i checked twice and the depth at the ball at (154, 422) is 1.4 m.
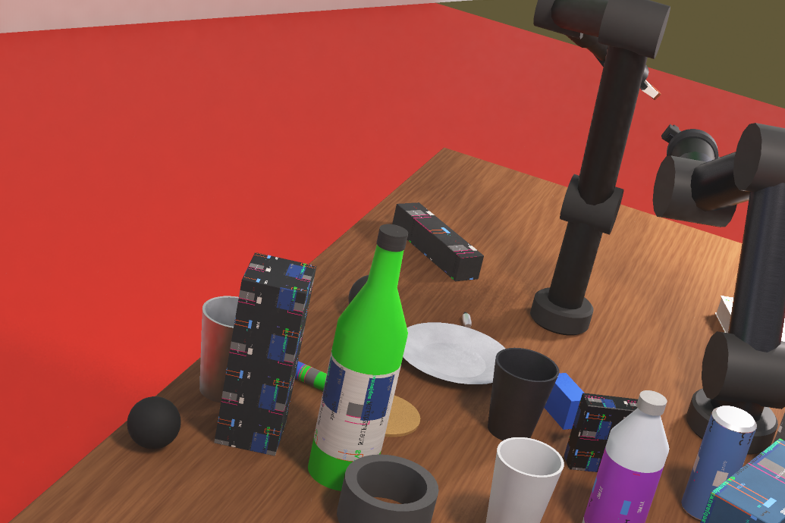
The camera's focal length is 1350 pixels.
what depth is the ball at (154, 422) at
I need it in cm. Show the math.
Distance from the camera = 140.0 cm (as stated)
Answer: 140.0 cm
